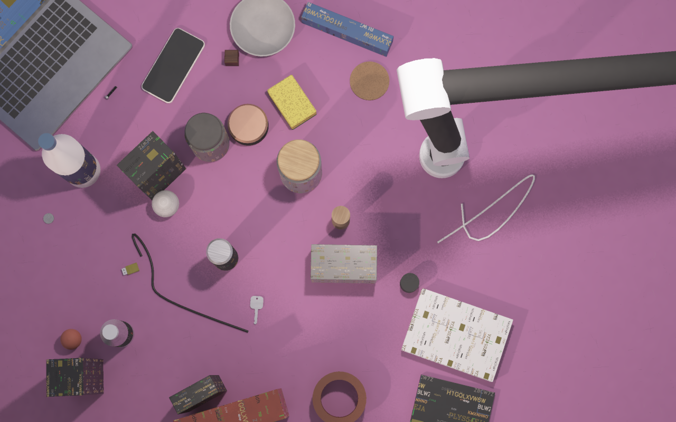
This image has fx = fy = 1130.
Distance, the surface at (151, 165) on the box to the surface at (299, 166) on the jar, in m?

about 0.3 m

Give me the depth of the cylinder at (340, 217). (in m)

about 2.3 m

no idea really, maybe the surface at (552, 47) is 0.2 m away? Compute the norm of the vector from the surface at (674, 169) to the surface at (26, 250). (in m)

about 1.4 m

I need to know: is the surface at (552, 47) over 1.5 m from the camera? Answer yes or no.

yes

